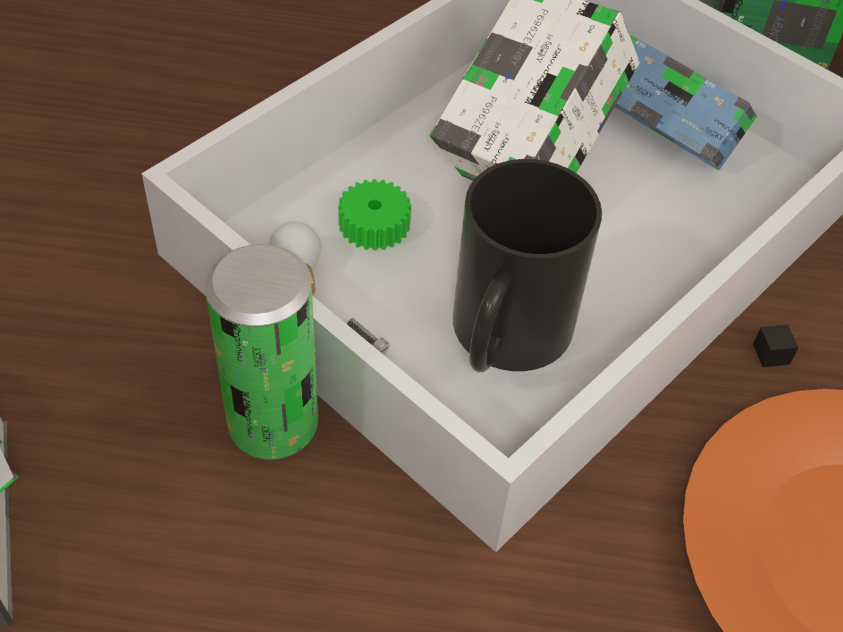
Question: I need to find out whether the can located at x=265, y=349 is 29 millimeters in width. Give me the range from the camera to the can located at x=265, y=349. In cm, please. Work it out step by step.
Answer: Physical size ≈ 5.0 cm
Endpoints: (216, 354), (314, 349)
Size in the image = √((314 - 216)² + (354 - 349)²) = 98 px
Focal length ≈ 1120 px
Depth = focal length · physical size / size in the image = 1120 · 5.0 / 98 = 57.1 cm
